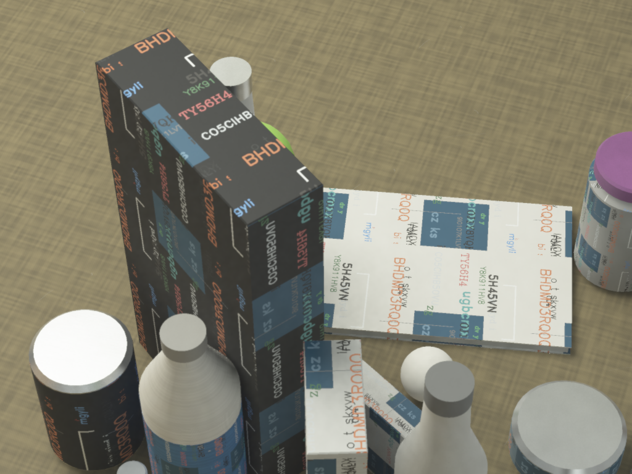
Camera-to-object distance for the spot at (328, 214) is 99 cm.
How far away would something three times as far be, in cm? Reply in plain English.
That would be 297 cm.

